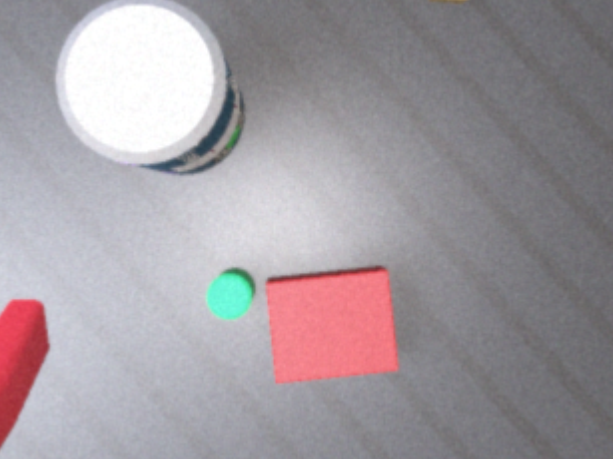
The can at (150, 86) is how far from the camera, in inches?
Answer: 12.4 inches
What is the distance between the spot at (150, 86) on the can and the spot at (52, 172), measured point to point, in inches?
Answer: 5.9 inches
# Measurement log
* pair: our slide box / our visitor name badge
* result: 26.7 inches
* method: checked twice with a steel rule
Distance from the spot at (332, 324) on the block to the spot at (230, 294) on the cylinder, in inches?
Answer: 1.7 inches
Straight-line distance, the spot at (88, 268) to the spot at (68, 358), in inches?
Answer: 1.5 inches
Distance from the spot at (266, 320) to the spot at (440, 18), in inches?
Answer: 6 inches
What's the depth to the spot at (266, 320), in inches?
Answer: 17.8 inches
